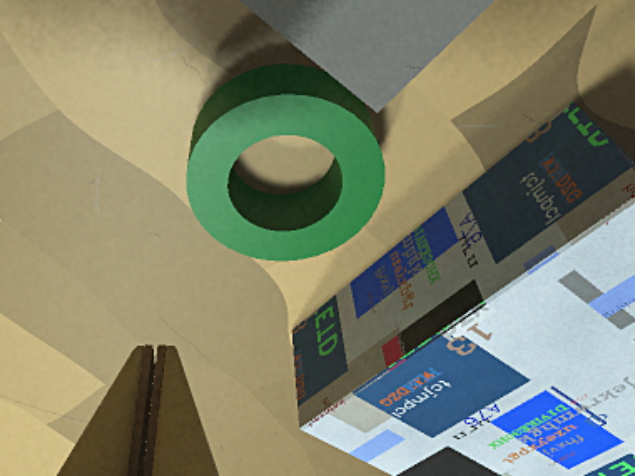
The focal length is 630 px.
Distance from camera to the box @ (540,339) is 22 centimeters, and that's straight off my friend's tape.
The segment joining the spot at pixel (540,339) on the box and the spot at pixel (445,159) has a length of 7 centimeters.
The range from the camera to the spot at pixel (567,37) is 21 centimeters.
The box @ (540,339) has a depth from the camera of 22 centimeters.
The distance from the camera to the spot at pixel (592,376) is 23 centimeters.
